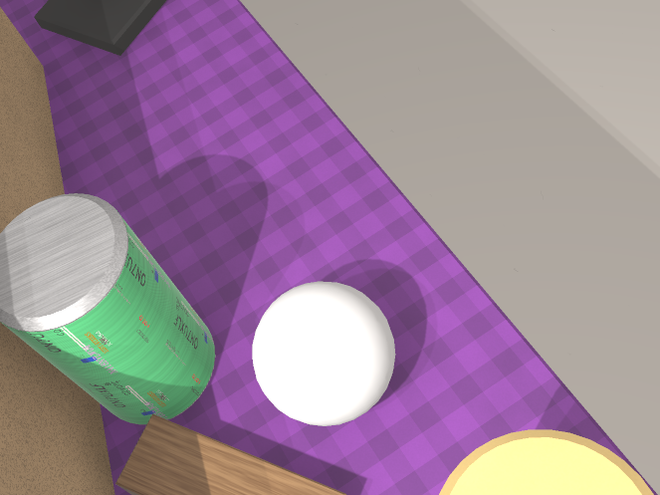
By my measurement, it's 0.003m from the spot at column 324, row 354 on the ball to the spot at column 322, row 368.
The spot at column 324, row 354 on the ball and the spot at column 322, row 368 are 0.003m apart.
